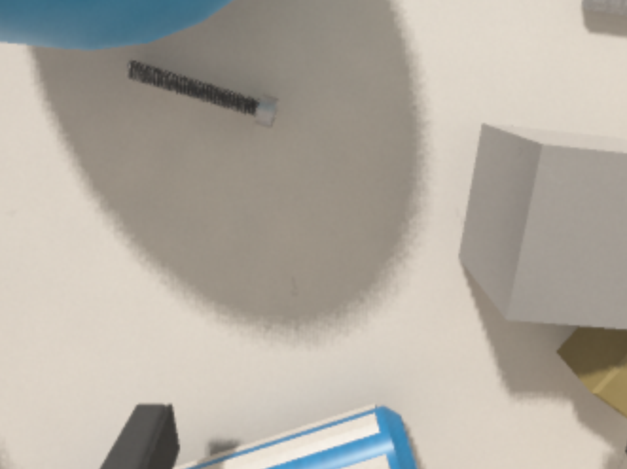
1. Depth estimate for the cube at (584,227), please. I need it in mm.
approximately 86 mm
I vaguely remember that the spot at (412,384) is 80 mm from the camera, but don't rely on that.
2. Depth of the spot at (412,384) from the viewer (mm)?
approximately 130 mm
